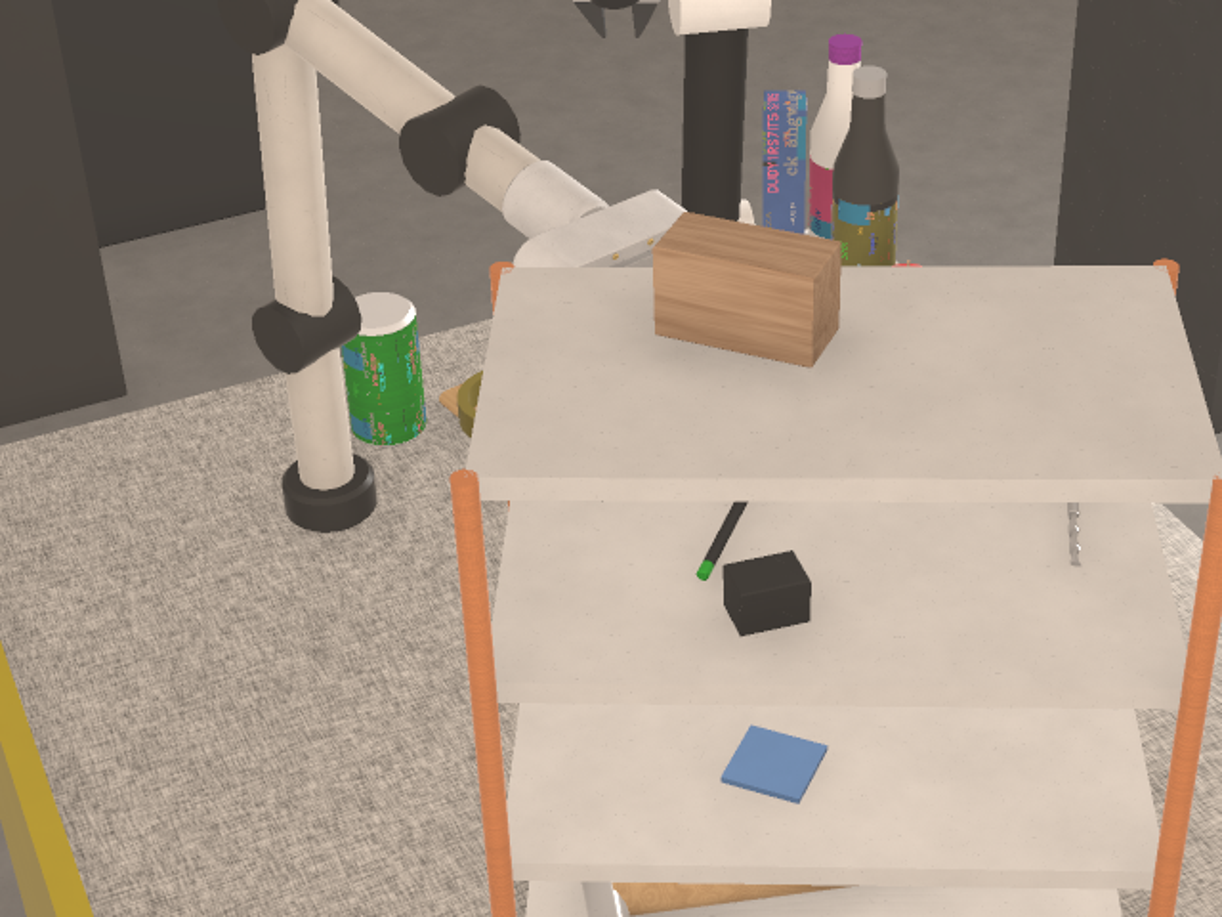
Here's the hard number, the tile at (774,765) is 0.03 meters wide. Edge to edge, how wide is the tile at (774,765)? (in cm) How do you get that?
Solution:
Actual size = 3.0 cm (as stated)
So the width is 3.0 cm.
